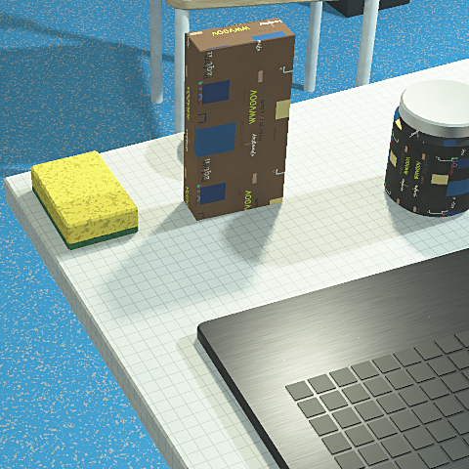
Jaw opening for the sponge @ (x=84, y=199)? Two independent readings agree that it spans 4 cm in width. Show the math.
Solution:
Real size = 4.0 cm (from the question)
So the width is 4.0 cm.
